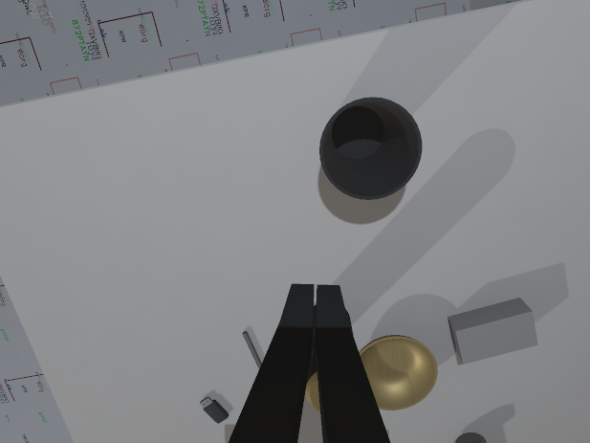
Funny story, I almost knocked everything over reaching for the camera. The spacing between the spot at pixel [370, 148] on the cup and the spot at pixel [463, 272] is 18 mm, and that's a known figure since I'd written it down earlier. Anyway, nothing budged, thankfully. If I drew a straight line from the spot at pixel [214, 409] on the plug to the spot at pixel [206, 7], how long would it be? About 104.3 centimetres.
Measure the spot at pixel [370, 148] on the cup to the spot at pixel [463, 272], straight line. I think there's been a mix-up: it looks like 18.1 centimetres, not 18 mm.
